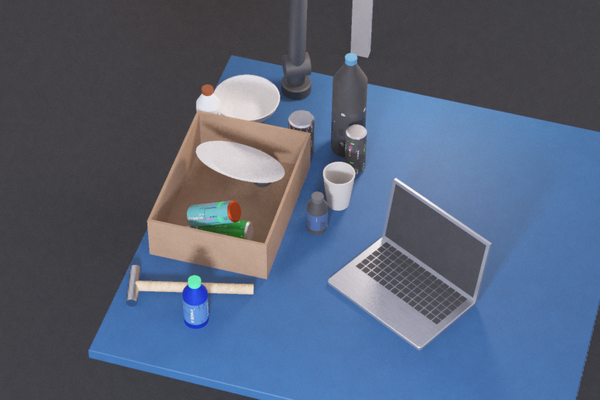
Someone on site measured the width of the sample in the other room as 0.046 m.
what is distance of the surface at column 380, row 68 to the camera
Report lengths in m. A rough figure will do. 6
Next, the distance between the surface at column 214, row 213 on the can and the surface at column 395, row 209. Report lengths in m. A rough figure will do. 0.4
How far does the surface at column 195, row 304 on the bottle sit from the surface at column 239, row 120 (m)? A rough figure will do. 0.6
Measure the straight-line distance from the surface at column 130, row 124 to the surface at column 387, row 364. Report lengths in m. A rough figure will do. 1.7
